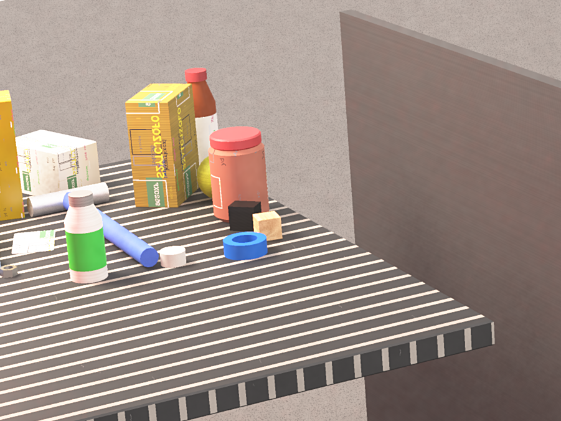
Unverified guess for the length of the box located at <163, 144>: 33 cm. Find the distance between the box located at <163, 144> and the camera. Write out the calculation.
True size ≈ 17.2 cm
Edge pixels: (157, 83), (168, 207)
Size in pixels = √((168 - 157)² + (207 - 83)²) = 124 px
Focal length ≈ 2130 px
Depth = focal length × true size / size in pixels = 2130 × 17.2 / 124 = 295.5 cm
